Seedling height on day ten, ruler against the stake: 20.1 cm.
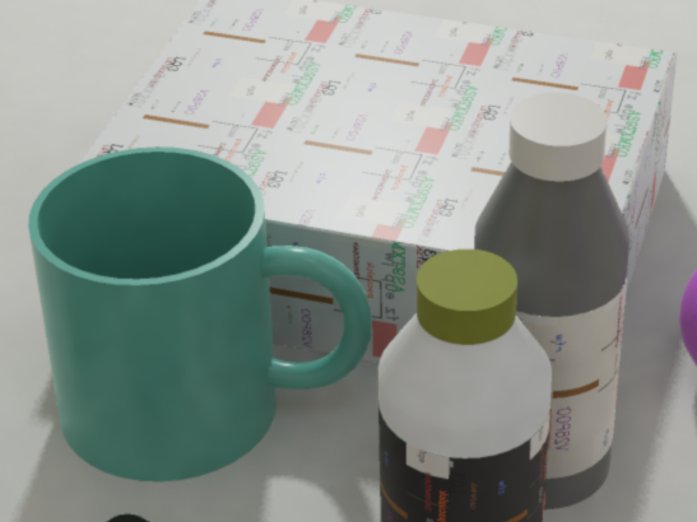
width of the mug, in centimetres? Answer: It measures about 10.8 cm.
